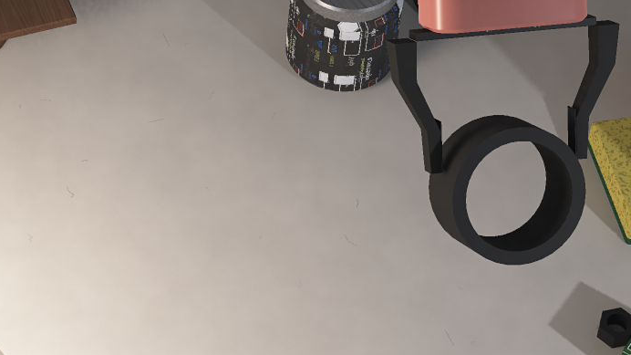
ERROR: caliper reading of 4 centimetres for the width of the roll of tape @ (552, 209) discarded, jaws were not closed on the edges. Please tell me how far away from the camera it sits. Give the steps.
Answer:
Actual size ≈ 10.2 cm
Edges: (442, 158), (577, 225)
Size in the image = √((577 - 442)² + (225 - 158)²) = 151 px
Focal length ≈ 2810 px
Distance from the camera = focal length × actual size / size in the image = 2810 × 10.2 / 151 = 189.8 cm
